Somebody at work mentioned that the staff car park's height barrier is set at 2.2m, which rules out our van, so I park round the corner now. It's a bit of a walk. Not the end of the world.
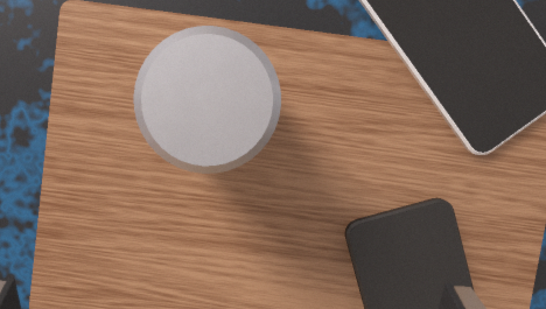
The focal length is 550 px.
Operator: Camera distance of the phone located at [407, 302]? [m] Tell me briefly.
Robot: It's about 0.378m away.
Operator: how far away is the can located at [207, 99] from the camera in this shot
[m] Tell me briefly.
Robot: 0.238m, roughly.
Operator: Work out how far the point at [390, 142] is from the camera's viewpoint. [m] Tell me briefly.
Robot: The depth is 0.373m.
